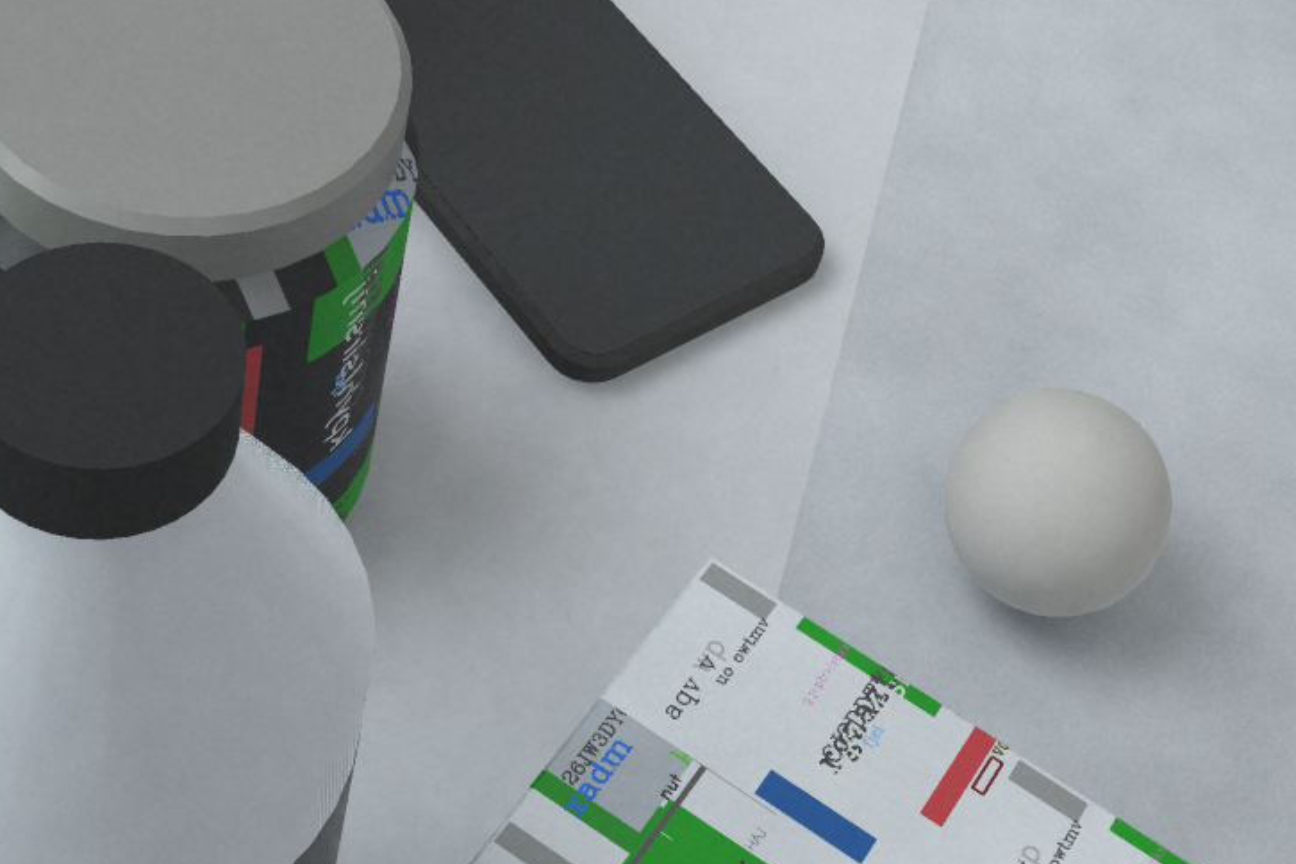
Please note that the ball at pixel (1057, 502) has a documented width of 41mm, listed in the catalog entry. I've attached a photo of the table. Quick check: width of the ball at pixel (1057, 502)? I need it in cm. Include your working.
Real size = 4.1 cm (your figure)
No estimate is needed, so the answer is 4.1 cm.
